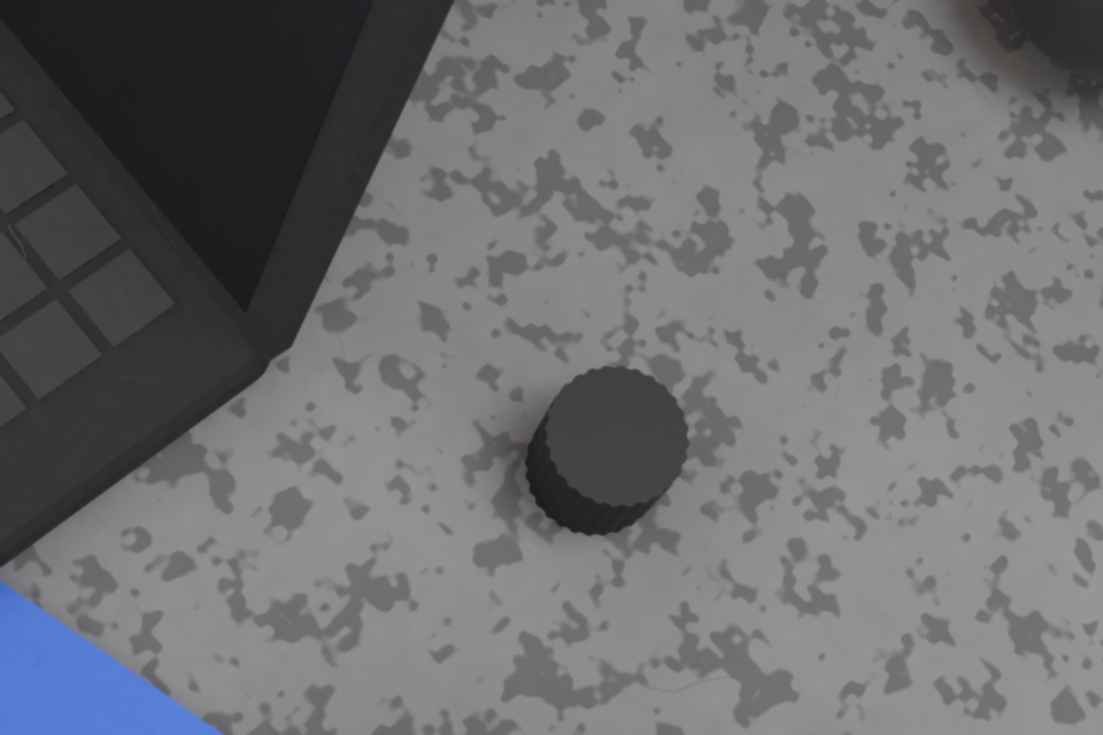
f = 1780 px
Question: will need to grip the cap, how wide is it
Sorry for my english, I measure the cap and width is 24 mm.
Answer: 24 mm

